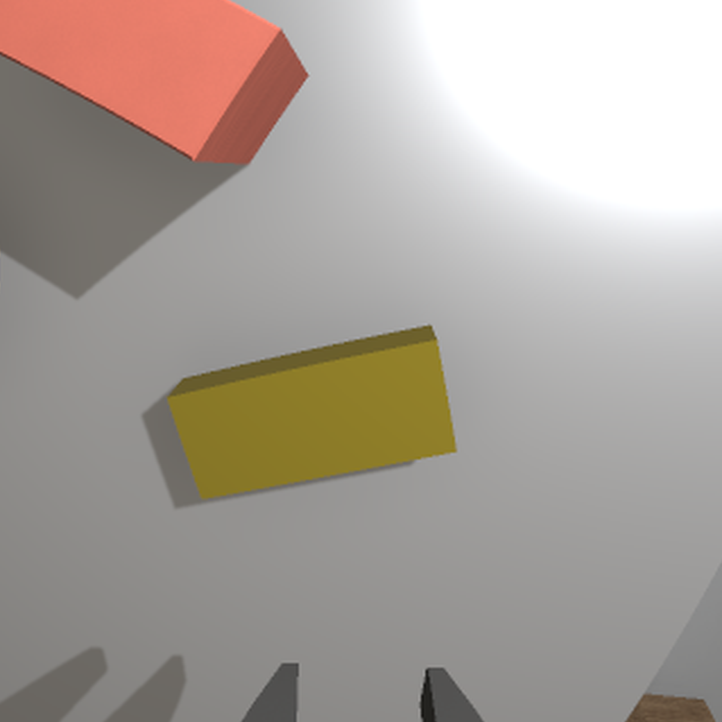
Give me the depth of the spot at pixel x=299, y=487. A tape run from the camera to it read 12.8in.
The camera is 12.8in from the spot at pixel x=299, y=487.
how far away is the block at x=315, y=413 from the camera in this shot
That's 11.2in.
